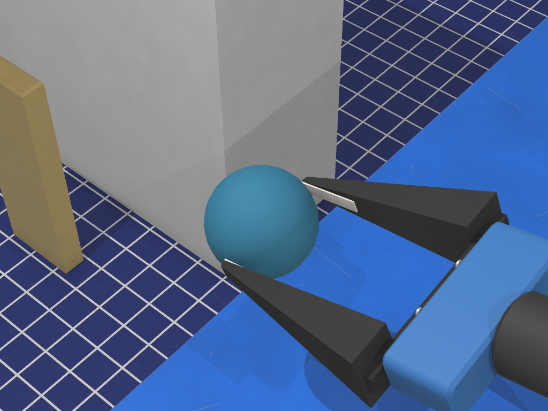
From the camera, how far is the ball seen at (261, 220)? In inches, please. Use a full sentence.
Along the camera's viewing axis, the ball seen at (261, 220) is 22.3 inches out.
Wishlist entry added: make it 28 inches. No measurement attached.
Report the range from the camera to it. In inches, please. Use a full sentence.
The camera is separated from the ball seen at (261, 220) by 22.3 inches.
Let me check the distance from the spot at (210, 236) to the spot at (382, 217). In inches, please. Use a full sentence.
The straight-line distance between the spot at (210, 236) and the spot at (382, 217) is 3.9 inches.
